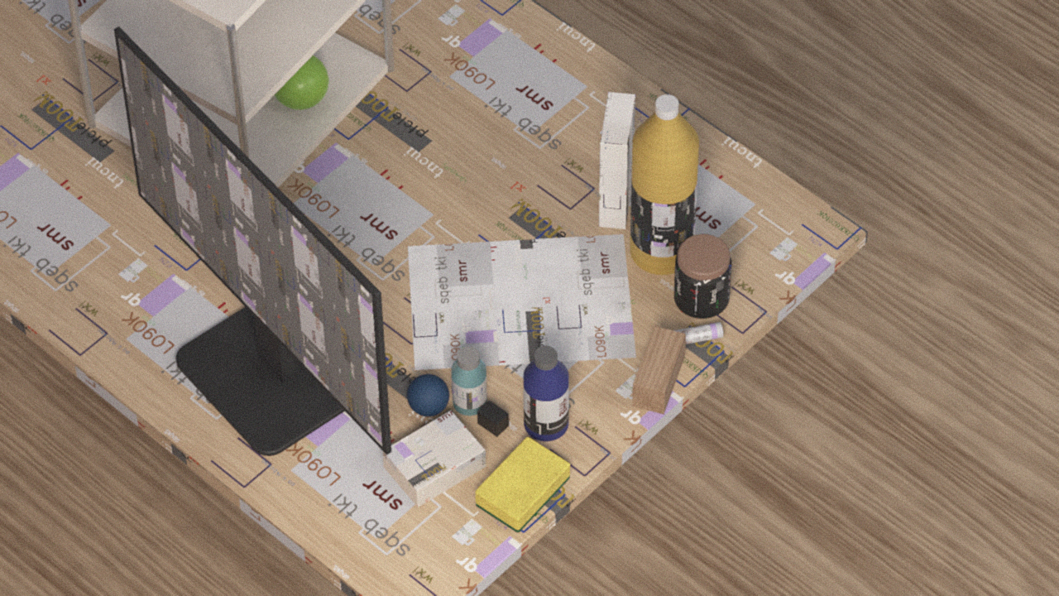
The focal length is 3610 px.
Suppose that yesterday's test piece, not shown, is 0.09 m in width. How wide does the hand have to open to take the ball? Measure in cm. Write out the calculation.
Depth ~ 475.7 cm
Edges: (407, 395), (448, 395)
Span in the image = 448 - 407 = 41 px
Real span = depth * span in the image / focal length = 475.7 * 41 / 3610 = 5.4 cm
